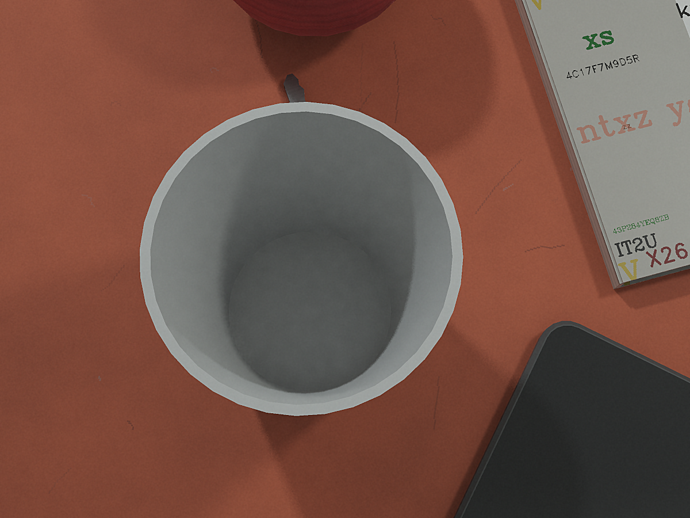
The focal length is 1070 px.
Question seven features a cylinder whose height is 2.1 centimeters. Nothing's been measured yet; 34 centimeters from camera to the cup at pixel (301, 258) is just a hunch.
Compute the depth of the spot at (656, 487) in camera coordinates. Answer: That's 36.2 centimeters.
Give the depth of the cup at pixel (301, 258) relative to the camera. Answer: 38.5 centimeters from the camera.
